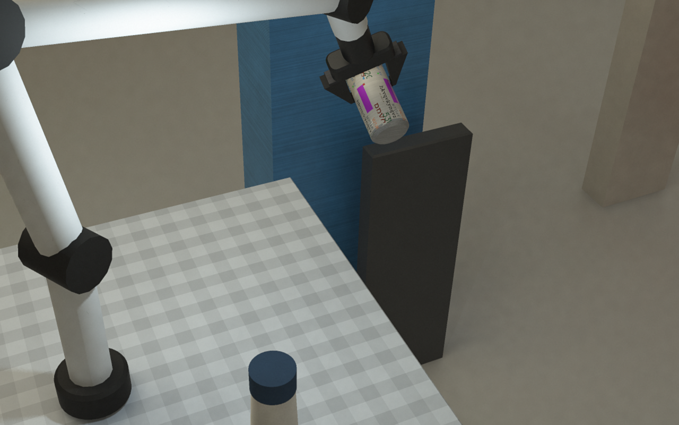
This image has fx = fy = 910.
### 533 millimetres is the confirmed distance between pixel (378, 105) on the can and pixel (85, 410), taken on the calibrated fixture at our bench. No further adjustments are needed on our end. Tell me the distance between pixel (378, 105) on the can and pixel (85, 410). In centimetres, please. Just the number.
53.3

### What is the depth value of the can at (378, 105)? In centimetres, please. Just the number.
118.4

